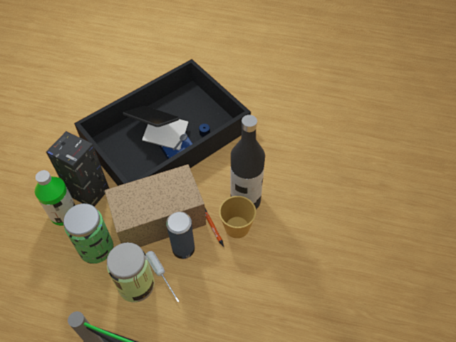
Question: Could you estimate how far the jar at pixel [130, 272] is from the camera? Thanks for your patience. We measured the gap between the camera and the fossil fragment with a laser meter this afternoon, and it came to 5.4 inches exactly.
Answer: 37.5 inches

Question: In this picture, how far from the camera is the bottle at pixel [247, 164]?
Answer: 40.5 inches

